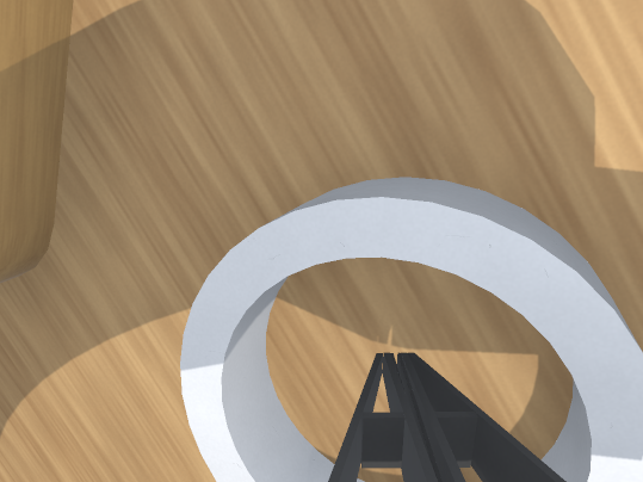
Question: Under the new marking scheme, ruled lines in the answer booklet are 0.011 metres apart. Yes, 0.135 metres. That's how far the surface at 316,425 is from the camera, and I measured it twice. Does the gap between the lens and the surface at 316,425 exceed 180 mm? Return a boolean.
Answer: false

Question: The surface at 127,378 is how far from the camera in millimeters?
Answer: ~156 mm

